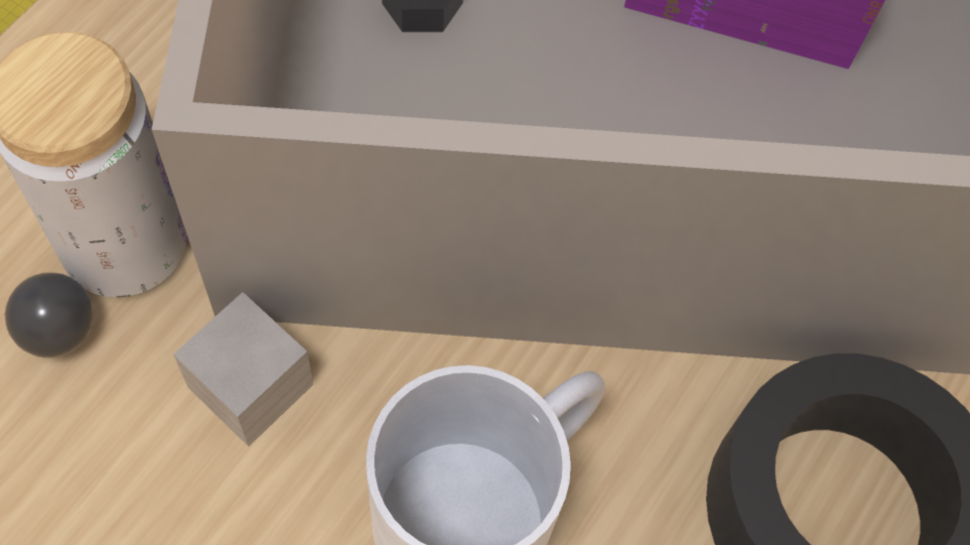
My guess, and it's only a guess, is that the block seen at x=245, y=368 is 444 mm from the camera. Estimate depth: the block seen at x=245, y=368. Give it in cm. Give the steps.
Real span ≈ 5.4 cm
Edges: (205, 327), (287, 409)
Span in the image = sqrt((287 - 205)^2 + (409 - 327)^2) = 116 px
Focal length ≈ 1270 px
Depth = focal length * real span / span in the image = 1270 * 5.4 / 116 = 59.1 cm
